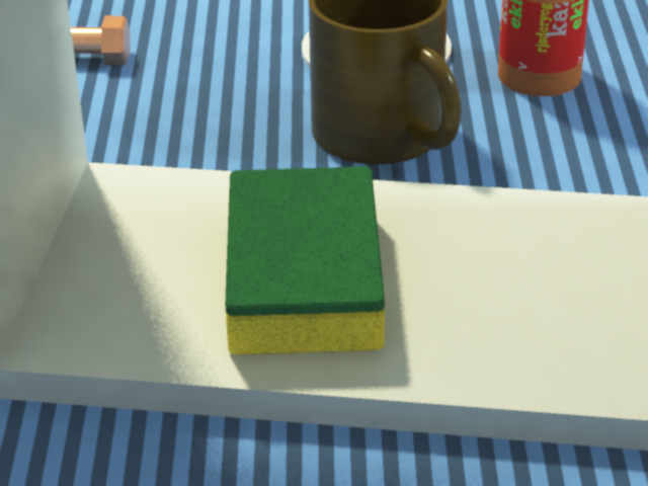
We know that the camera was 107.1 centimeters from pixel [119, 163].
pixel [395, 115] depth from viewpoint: 104.2 centimeters
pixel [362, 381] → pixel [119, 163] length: 30.6 centimeters
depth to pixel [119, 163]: 107.1 centimeters
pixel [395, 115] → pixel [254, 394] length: 27.3 centimeters
